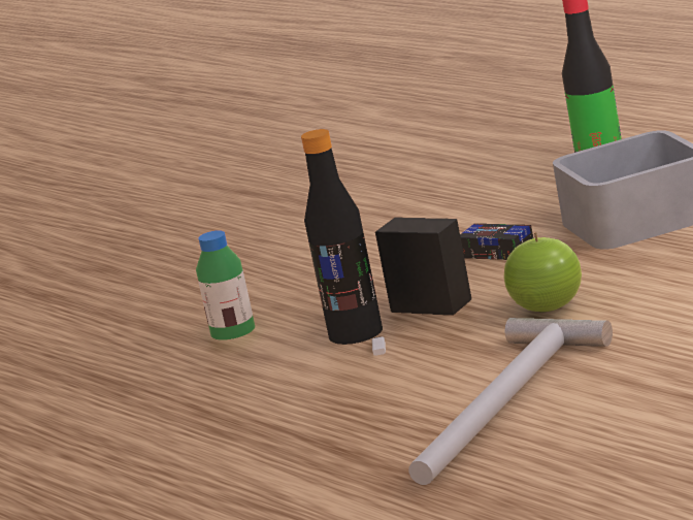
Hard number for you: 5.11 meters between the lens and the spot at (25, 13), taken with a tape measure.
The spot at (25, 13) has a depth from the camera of 5.11 meters.
